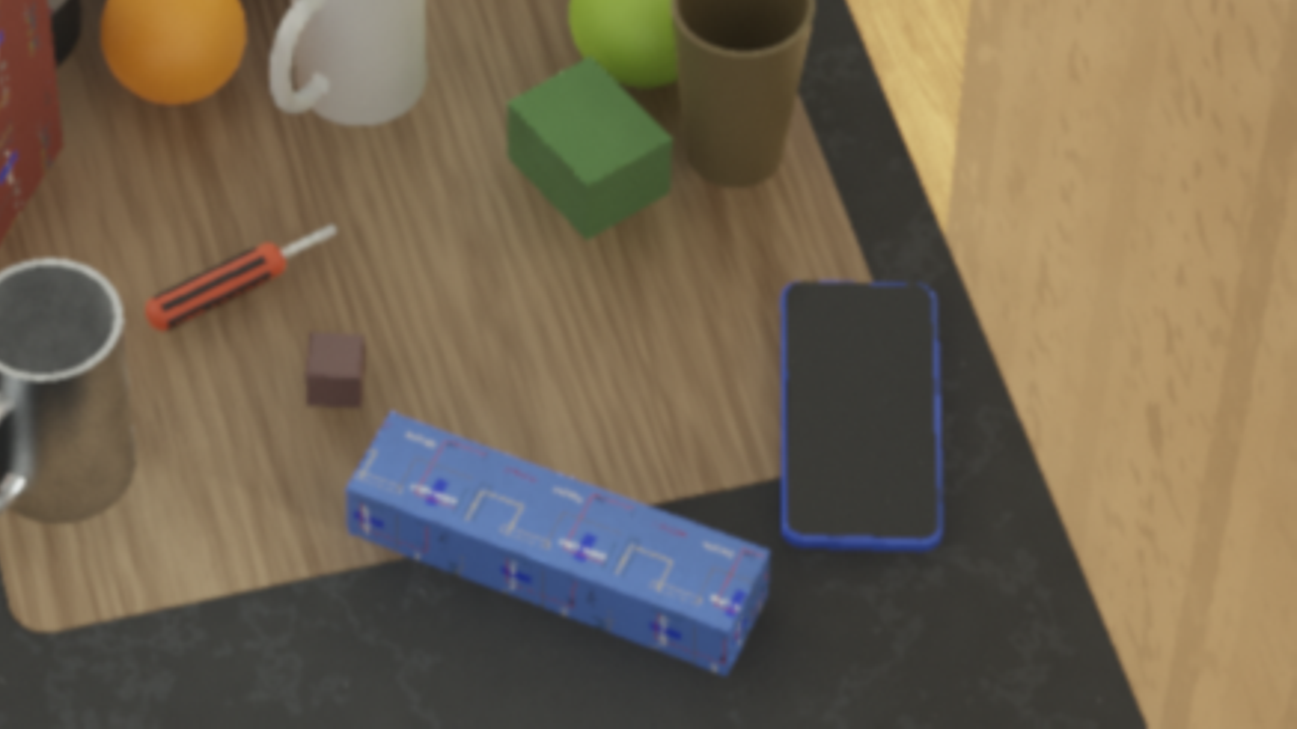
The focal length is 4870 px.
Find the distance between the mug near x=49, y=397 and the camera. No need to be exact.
About 7 ft
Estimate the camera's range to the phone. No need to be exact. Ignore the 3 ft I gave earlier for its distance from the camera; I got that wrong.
About 7 ft
